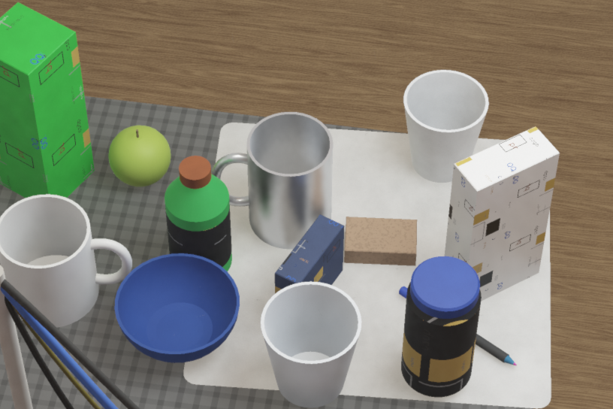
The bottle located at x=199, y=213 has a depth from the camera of 1.66 m.
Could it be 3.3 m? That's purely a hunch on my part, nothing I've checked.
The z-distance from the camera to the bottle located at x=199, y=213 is 1.66 m.
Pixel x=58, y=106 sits 1.71 m from the camera.
